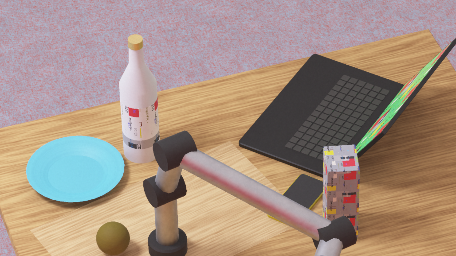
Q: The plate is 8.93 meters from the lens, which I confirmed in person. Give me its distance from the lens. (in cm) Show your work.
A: Depth = 893.0 cm (given)
No estimate is needed, so the answer is 893.0 cm.
